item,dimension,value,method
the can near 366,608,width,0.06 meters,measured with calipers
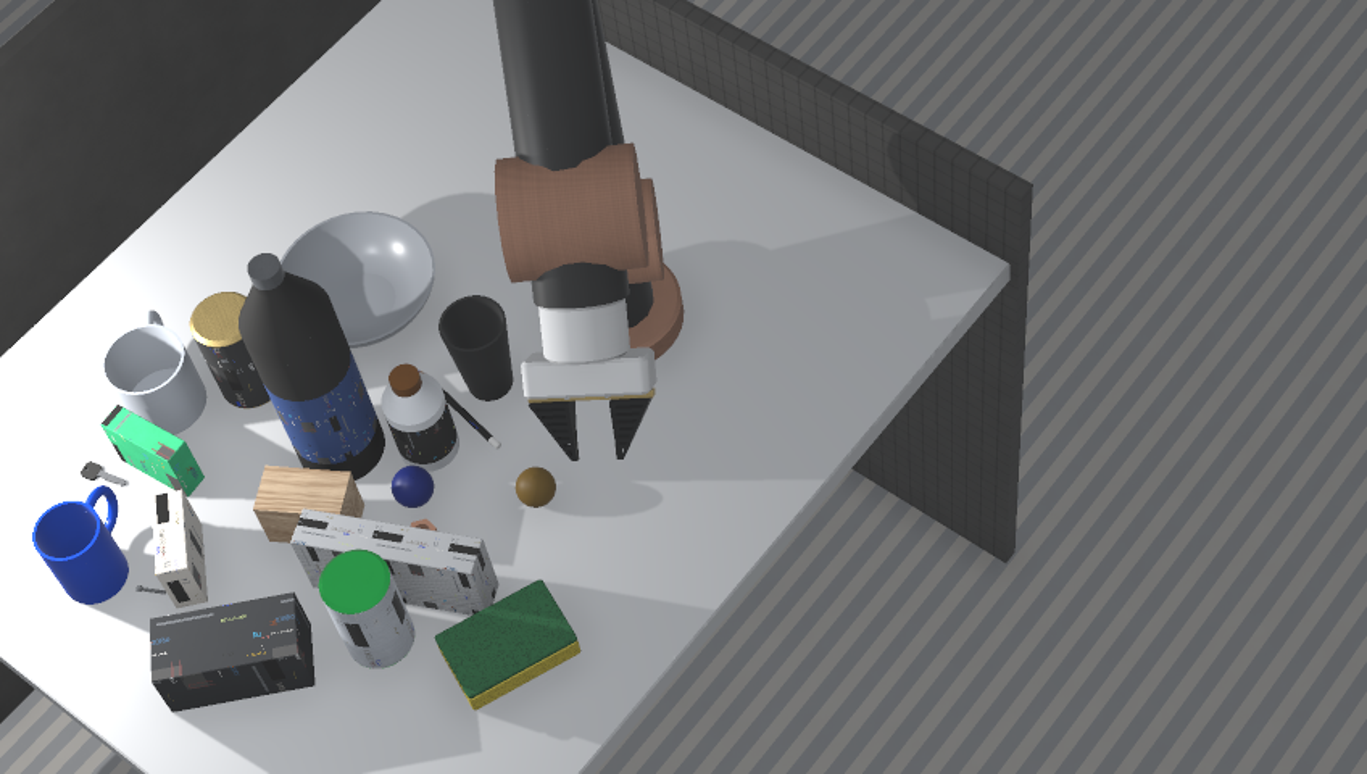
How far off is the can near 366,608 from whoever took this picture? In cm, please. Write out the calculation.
Actual span ≈ 6.0 cm (from the question)
Edge pixels: (335, 625), (398, 593)
Span in pixels = sqrt((398 - 335)^2 + (625 - 593)^2) = 71 px
Focal length ≈ 2260 px
Depth = focal length * actual span / span in pixels = 2260 * 6.0 / 71 = 191.0 cm
